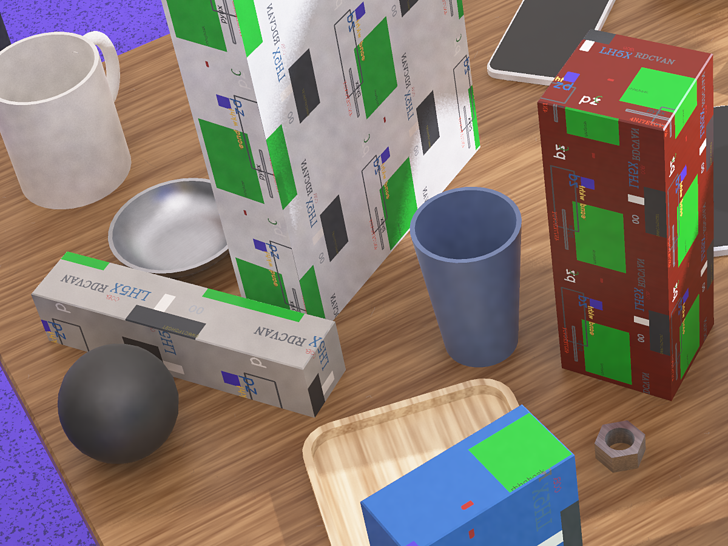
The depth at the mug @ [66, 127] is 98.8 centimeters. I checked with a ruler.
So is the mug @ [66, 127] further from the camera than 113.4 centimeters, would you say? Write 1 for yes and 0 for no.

0

